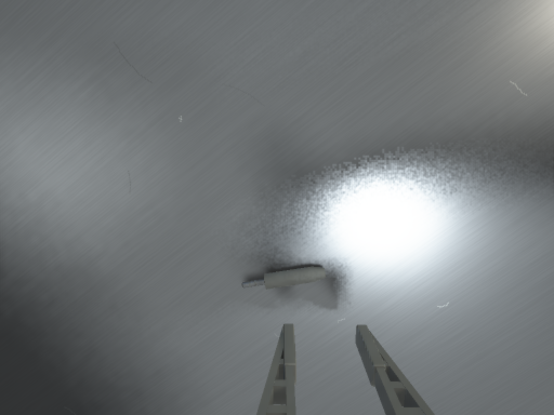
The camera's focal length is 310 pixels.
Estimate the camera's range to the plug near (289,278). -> 17.9 centimeters
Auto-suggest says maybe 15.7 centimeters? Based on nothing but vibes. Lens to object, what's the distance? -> 17.9 centimeters
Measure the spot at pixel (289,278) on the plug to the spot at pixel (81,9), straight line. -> 18.7 centimeters
